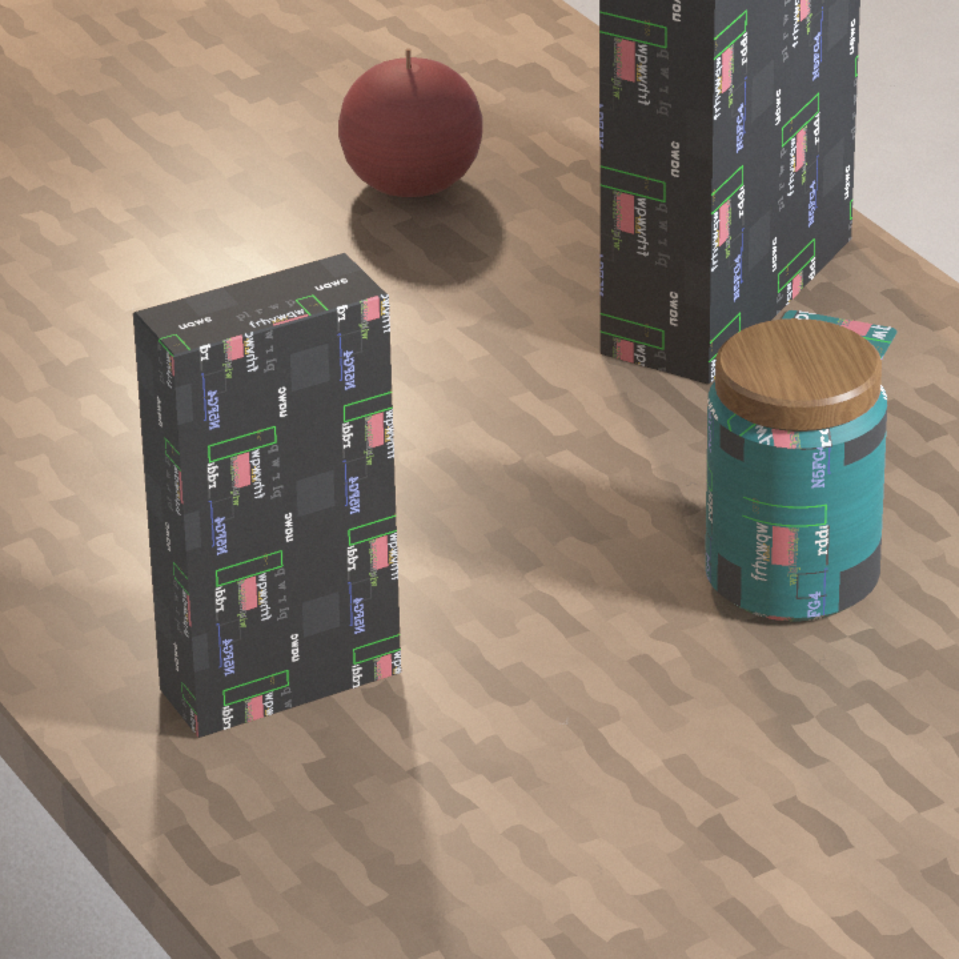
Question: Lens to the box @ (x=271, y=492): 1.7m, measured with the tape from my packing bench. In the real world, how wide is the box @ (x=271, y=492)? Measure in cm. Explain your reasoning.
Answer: Distance: about 170.0 cm (from the question)
Edges: (147, 504), (394, 486)
Apparent size = sqrt((394 - 147)^2 + (504 - 486)^2) = 248 px
Focal length: about 4210 px
Physical size = distance * apparent size / focal length = 170.0 * 248 / 4210 = 10.0 cm
